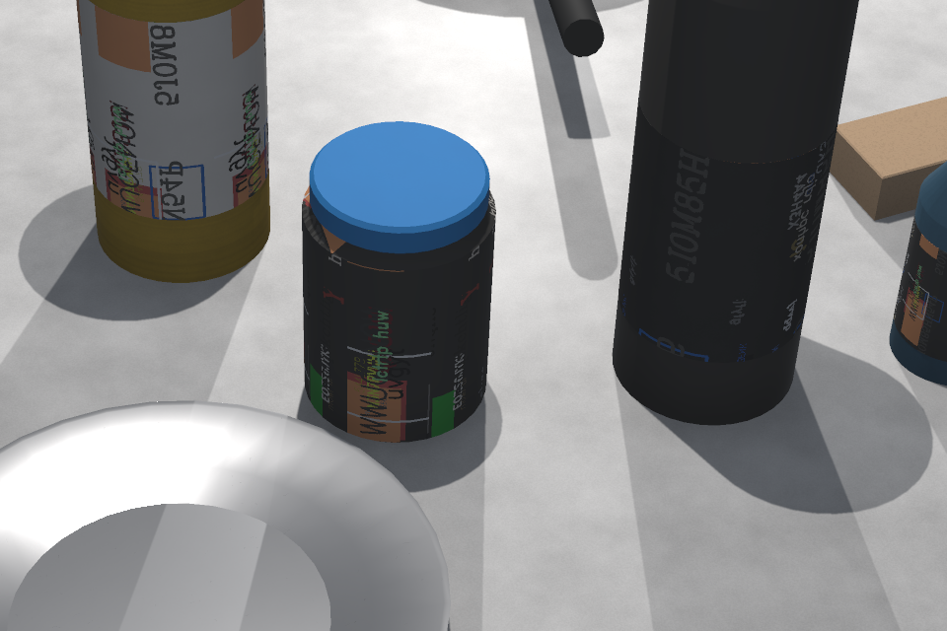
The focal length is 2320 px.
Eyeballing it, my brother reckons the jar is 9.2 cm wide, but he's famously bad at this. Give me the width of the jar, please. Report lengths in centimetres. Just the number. 8.4
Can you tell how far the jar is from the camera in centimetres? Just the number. 100.1
